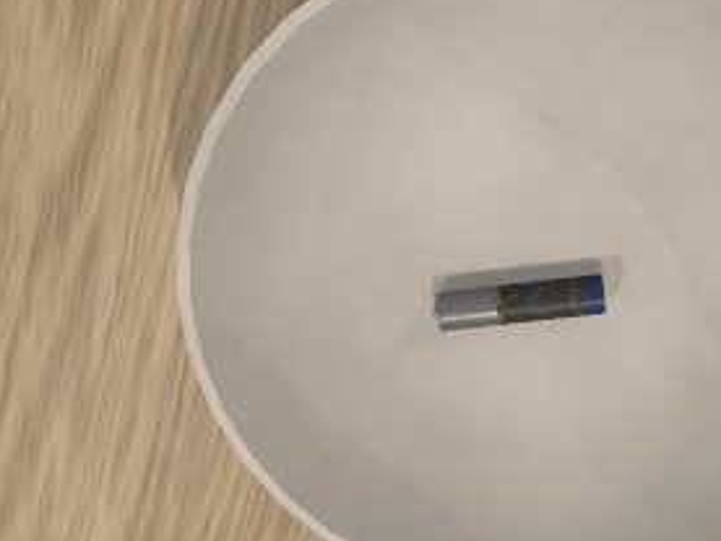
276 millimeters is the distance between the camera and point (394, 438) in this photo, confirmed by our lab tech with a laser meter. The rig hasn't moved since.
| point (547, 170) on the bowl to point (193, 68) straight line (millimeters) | 79 |
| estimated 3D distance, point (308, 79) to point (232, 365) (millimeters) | 62 |
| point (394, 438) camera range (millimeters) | 276 |
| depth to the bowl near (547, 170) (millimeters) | 258 |
